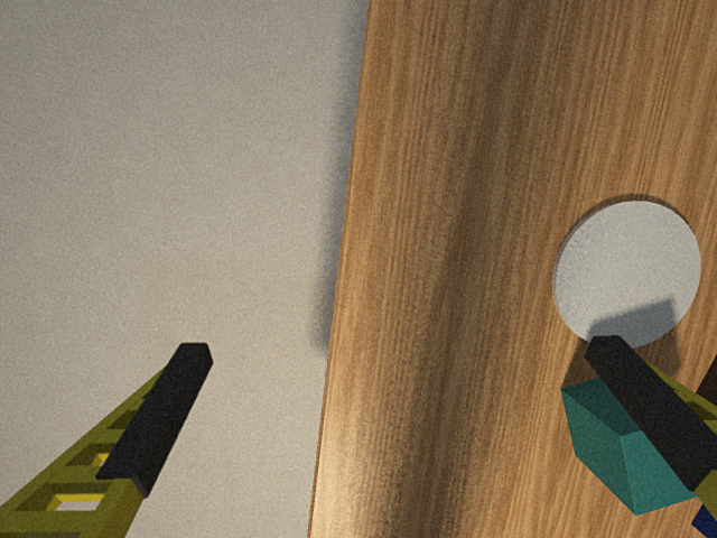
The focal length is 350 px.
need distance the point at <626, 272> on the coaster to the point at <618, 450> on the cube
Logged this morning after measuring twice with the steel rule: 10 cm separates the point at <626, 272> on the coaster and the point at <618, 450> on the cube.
10 cm
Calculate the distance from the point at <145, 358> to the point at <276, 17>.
81.7 cm
